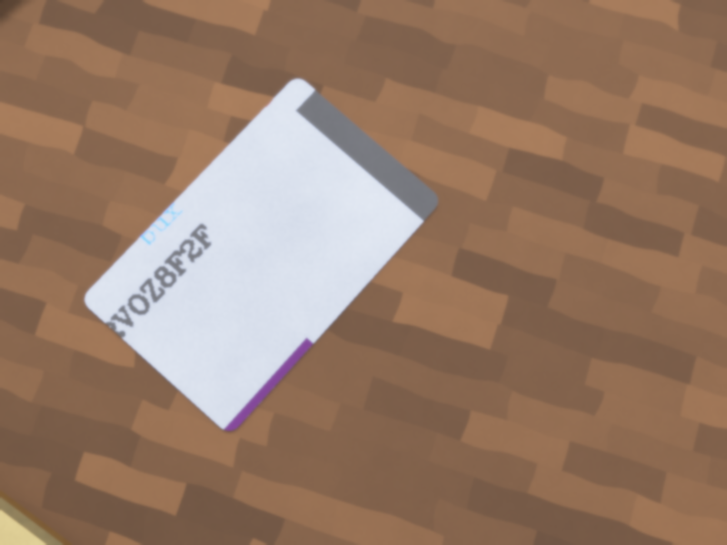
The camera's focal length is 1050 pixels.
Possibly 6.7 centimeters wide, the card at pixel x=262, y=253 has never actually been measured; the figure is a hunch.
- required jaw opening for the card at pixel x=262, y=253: 5.4 centimeters.
